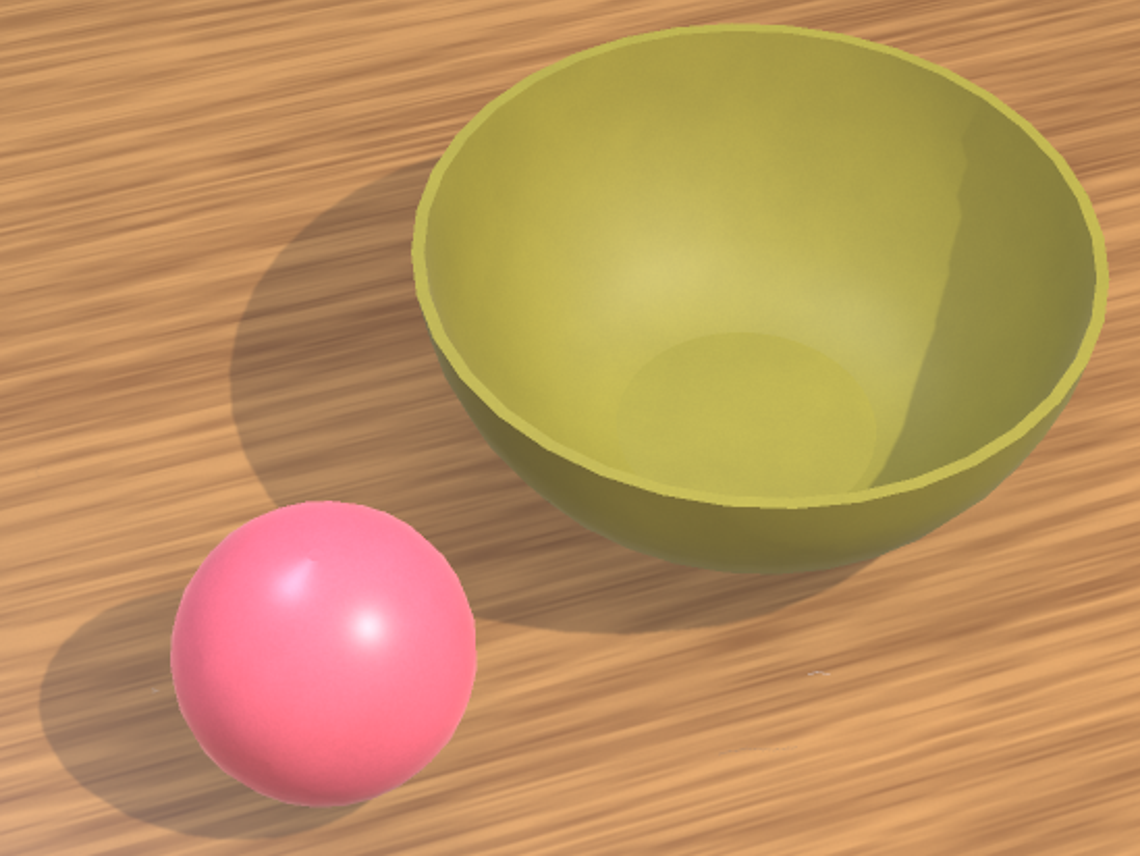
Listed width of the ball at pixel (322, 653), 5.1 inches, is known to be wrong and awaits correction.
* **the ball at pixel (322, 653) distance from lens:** 22.5 inches
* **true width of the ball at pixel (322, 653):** 2.5 inches
